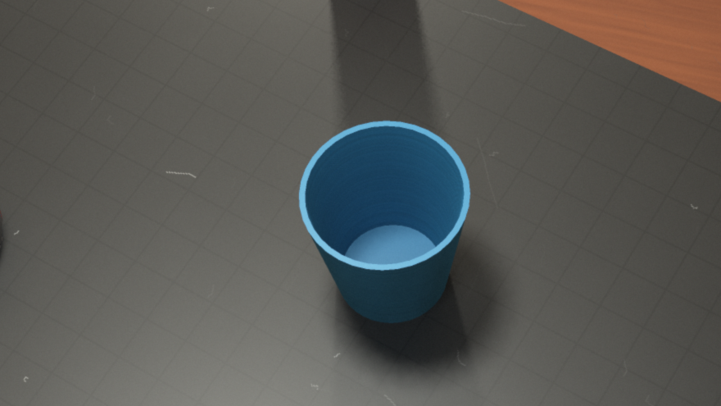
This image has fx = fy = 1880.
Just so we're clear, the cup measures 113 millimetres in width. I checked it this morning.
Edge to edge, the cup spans 113 millimetres.
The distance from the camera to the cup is 1364 millimetres.
